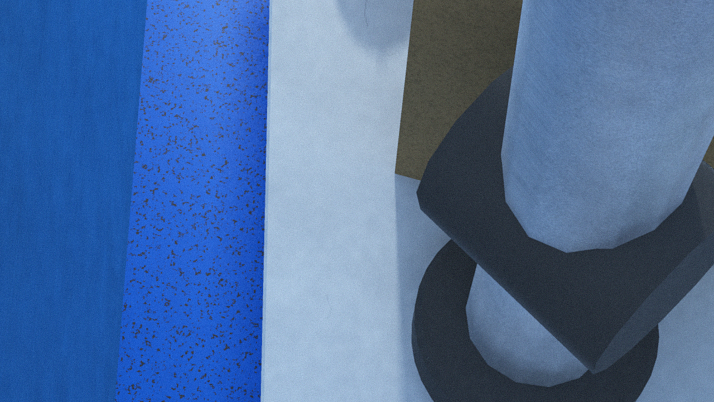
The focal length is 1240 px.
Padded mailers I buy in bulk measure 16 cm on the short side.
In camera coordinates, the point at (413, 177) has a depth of 79.3 cm.
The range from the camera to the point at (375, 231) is 77.5 cm.
